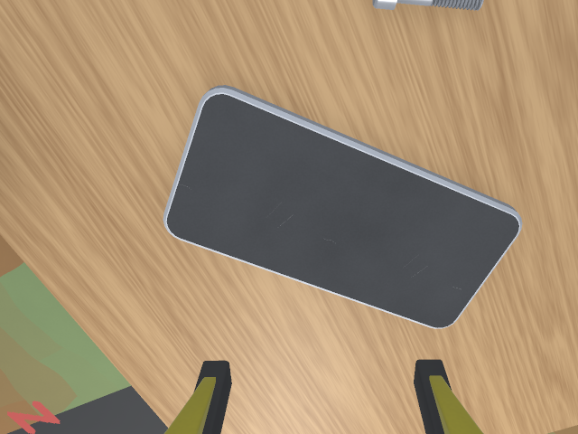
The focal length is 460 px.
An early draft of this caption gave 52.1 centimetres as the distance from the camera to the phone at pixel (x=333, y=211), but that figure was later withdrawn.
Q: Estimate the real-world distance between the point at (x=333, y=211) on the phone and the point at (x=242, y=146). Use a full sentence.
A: Between the point at (x=333, y=211) on the phone and the point at (x=242, y=146), the distance is 4.6 centimetres.
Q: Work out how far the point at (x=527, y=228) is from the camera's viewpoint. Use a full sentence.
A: The camera sees the point at (x=527, y=228) at a depth of 20 centimetres.
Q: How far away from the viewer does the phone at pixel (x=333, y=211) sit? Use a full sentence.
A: The phone at pixel (x=333, y=211) sits 19.1 centimetres from the camera.
